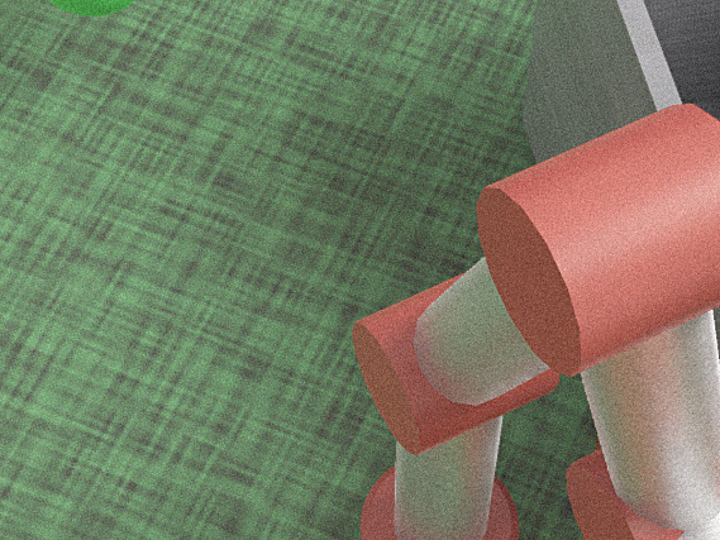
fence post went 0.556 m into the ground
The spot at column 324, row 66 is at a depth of 1.047 m.
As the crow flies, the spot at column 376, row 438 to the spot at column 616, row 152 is 0.448 m.
